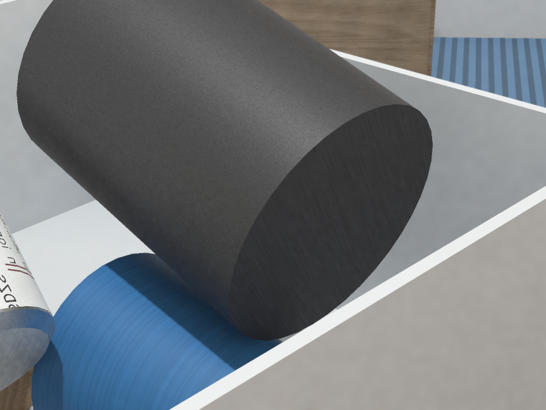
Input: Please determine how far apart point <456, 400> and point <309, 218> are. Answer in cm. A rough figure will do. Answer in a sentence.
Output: Measured point to point, point <456, 400> and point <309, 218> are 7 cm apart.
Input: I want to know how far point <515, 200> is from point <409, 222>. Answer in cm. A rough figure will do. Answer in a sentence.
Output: Measured point to point, point <515, 200> and point <409, 222> are 5 cm apart.
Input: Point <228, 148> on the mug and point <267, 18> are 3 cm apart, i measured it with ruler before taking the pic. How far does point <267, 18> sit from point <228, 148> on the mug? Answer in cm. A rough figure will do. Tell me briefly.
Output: Straight-line distance, point <228, 148> on the mug to point <267, 18>: 3 cm.
